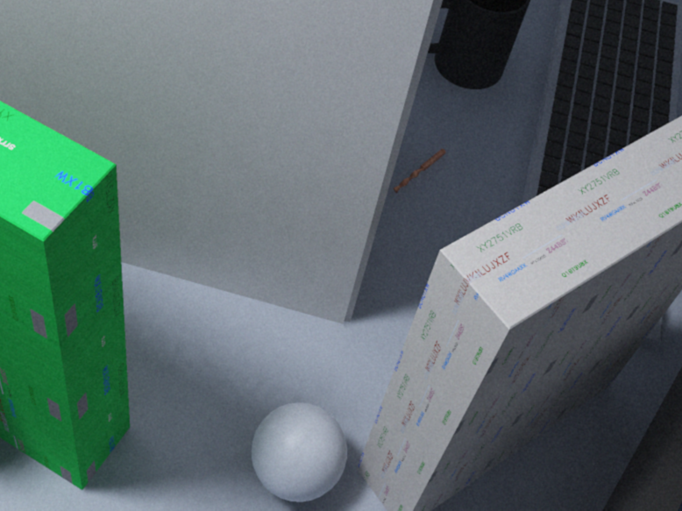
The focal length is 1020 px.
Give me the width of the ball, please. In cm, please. For the ball, the width is 6.5 centimetres.
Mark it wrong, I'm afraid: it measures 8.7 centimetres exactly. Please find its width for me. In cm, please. For the ball, the width is 8.7 centimetres.
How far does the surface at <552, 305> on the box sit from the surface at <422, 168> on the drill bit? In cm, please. The distance from the surface at <422, 168> on the drill bit to the surface at <552, 305> on the box is 55.4 centimetres.
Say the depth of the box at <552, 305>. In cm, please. The box at <552, 305> sits 69 centimetres from the camera.
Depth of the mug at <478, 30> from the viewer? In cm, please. Seen from the camera, the mug at <478, 30> lies at a depth of 126 centimetres.
